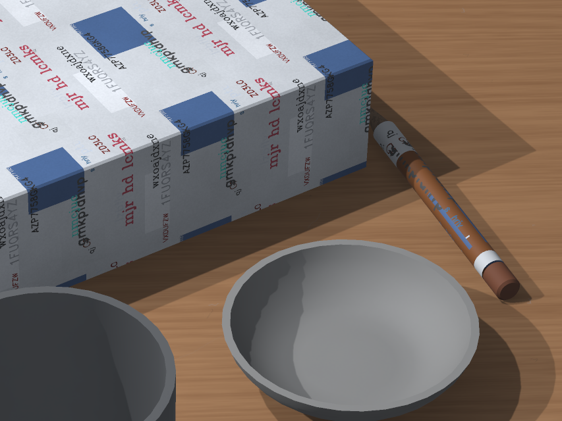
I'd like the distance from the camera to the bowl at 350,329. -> 38.5 inches.
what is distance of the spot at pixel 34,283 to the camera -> 38.7 inches.
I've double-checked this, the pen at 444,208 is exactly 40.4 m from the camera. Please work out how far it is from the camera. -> That 40.4 m doesn't fit this picture. I'd estimate 40.4 inches.
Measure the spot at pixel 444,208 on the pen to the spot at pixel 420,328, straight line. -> 2.7 inches.
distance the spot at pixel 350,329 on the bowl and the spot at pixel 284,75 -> 4.2 inches.
